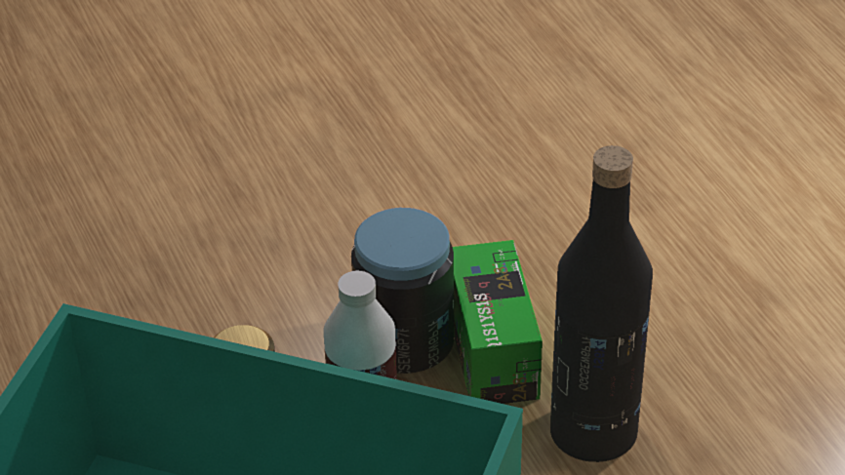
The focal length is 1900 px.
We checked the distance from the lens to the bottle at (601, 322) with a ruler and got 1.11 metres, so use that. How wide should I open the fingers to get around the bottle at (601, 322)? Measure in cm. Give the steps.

Depth ≈ 111.0 cm (from the question)
Edge pixels: (556, 301), (649, 306)
Size in pixels = √((649 - 556)² + (306 - 301)²) = 93 px
Actual size = depth · size in pixels / focal length = 111.0 · 93 / 1900 = 5.4 cm
